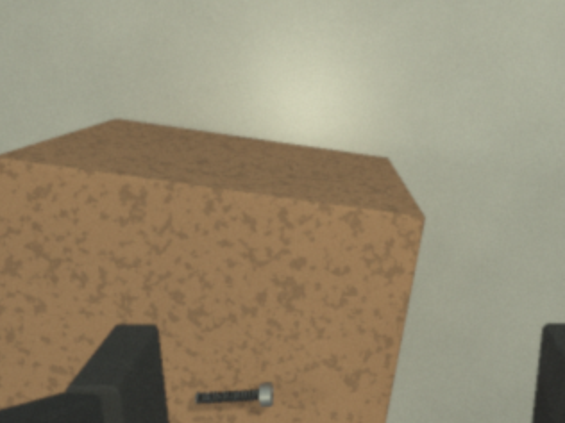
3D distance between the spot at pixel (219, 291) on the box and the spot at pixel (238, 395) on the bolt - 2.5 centimetres
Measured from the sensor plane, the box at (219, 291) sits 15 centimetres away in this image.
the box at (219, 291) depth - 15 centimetres
